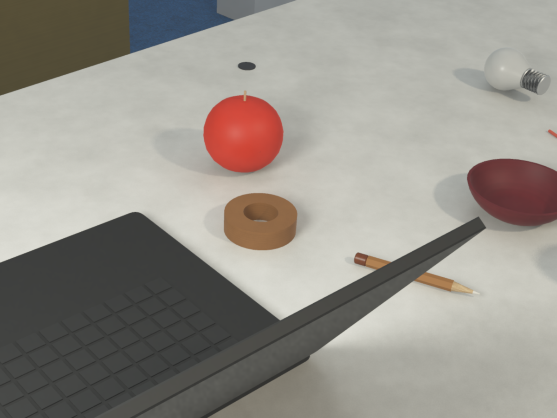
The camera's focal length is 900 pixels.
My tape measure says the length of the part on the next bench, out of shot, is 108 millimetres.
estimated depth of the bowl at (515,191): 908 millimetres
